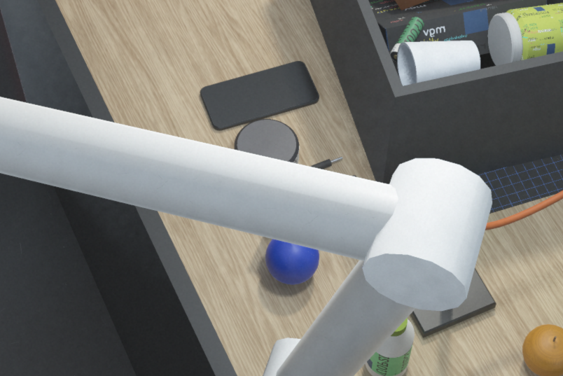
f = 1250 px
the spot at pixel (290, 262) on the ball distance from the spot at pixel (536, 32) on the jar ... 41.4 centimeters
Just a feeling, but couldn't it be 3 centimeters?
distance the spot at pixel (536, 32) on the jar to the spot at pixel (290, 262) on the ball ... 41.4 centimeters
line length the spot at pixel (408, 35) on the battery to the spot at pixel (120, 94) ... 41.6 centimeters
